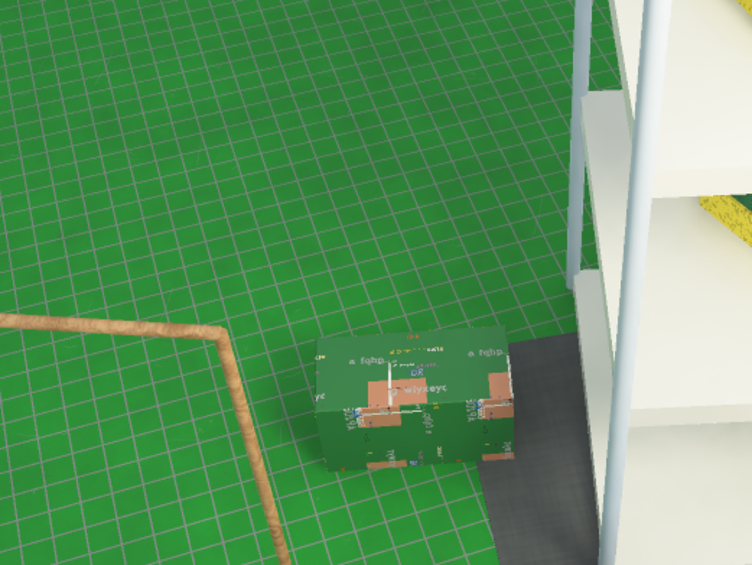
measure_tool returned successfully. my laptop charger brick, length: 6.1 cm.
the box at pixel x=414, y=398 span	14 cm
